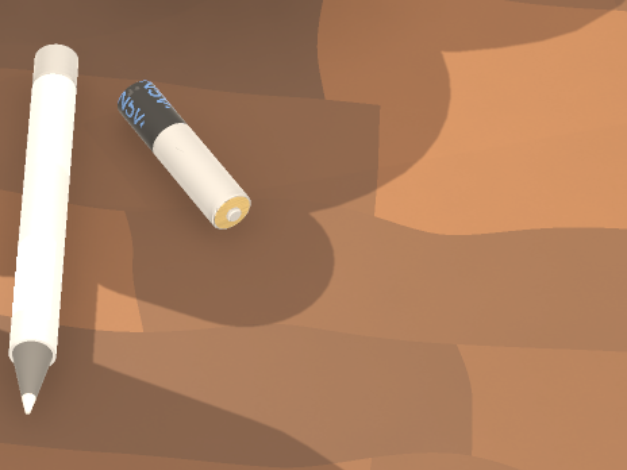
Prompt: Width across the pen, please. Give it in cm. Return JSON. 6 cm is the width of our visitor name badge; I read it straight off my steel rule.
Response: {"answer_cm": 1}

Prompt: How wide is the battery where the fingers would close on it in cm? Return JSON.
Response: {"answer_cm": 1}

